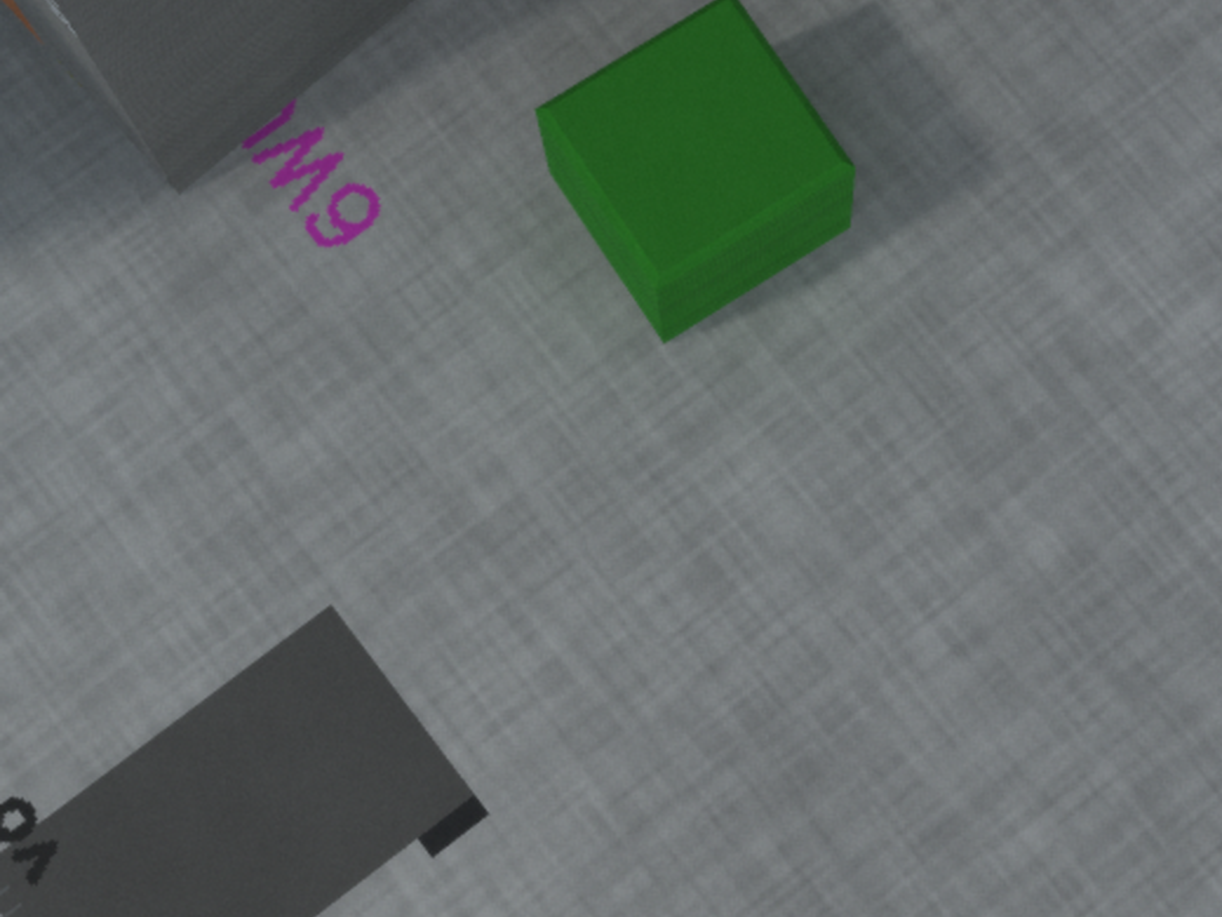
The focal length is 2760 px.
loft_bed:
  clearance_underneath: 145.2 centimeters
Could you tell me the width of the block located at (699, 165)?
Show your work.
Distance ≈ 39.2 cm
Edge pixels: (590, 232), (805, 97)
Span in pixels = √((805 - 590)² + (232 - 97)²) = 254 px
Real span = distance × span in pixels / focal length = 39.2 × 254 / 2760 = 3.6 cm
